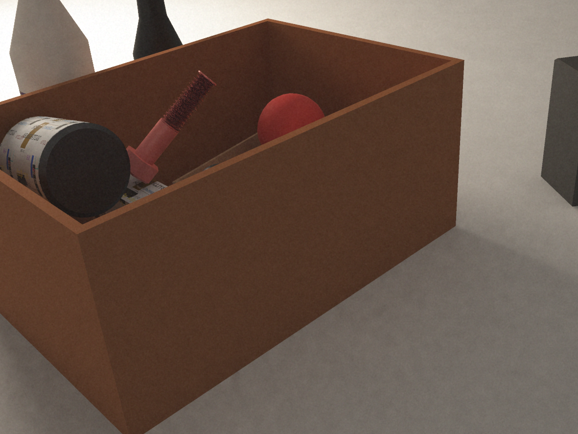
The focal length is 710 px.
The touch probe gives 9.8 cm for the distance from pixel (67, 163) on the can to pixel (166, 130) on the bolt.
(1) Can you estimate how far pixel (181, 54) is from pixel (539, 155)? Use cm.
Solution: 43.2
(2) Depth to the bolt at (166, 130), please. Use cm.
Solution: 61.1
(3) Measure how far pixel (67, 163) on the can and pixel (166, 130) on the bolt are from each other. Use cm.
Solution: 9.8
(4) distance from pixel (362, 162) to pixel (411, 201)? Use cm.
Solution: 9.1
